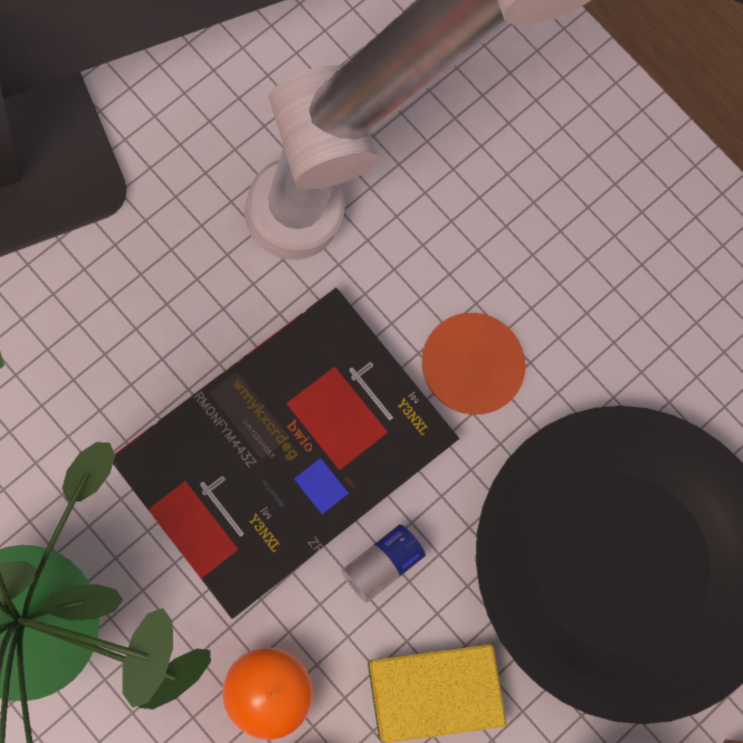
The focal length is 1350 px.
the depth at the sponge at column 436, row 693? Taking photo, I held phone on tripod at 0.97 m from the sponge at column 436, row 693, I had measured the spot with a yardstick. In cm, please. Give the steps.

Depth = 97.0 cm, as given
No estimate is needed, so the answer is 97.0 cm.
